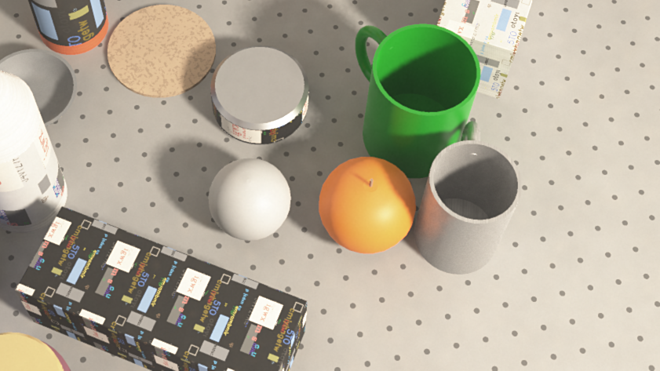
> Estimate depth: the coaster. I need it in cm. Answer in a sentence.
The camera sees the coaster at a depth of 98.7 centimetres.
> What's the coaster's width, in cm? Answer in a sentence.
Edge to edge, the coaster spans 9.8 centimetres.
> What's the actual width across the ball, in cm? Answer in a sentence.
The ball has a width of 6.4 centimetres.
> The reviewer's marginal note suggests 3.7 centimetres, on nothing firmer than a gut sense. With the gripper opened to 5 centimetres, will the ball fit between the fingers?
No.
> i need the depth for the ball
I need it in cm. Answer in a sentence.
Along the camera's viewing axis, the ball is 84.7 centimetres out.
